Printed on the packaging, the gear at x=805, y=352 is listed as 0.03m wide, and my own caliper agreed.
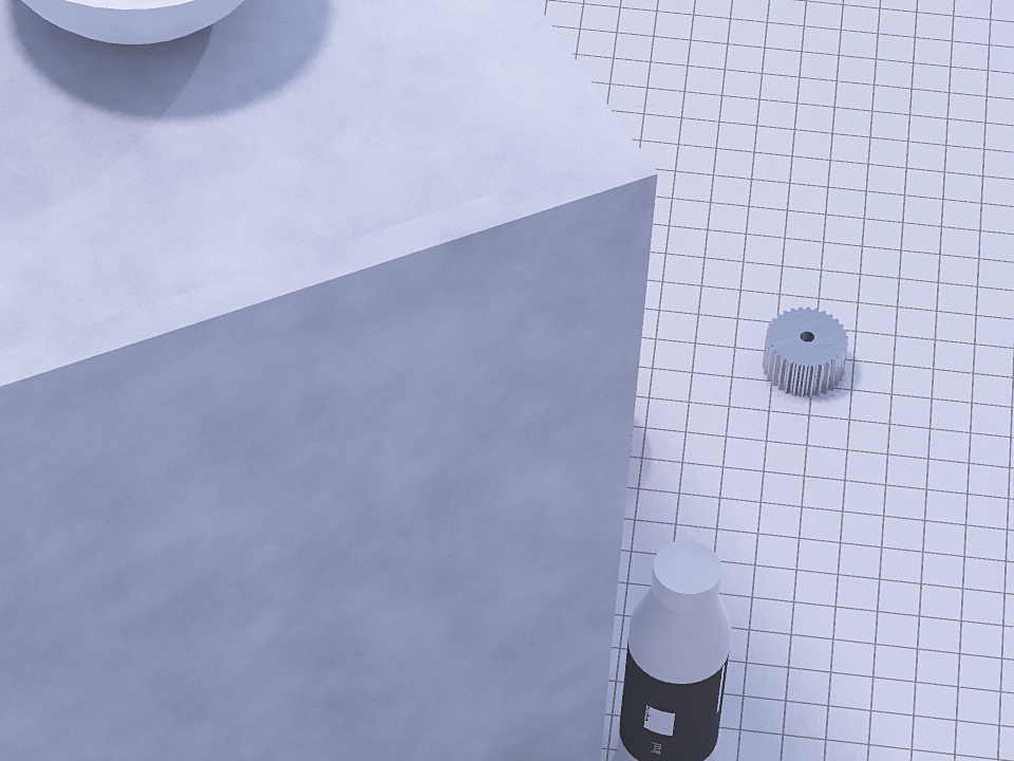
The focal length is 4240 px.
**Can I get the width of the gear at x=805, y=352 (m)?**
0.03m.

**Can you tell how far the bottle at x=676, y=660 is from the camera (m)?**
1.4m.

